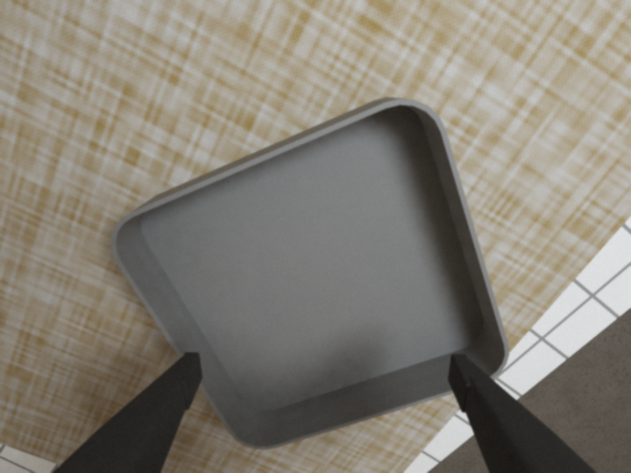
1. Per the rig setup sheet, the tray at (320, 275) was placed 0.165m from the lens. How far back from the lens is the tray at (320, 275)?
0.165m from the camera.
